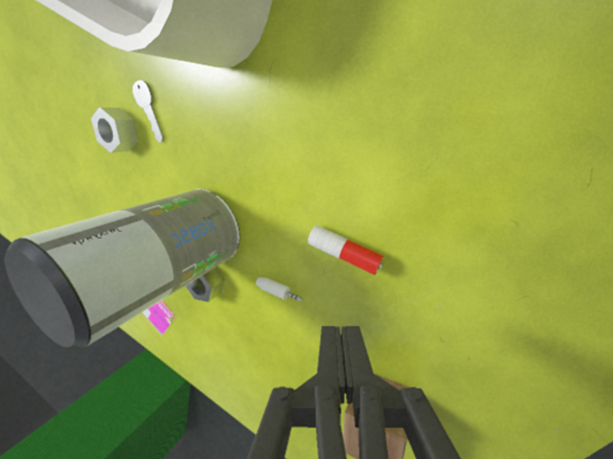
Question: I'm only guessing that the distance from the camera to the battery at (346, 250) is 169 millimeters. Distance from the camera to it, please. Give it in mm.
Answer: 183 mm.

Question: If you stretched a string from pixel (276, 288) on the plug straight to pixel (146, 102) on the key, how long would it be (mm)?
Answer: 184 mm.

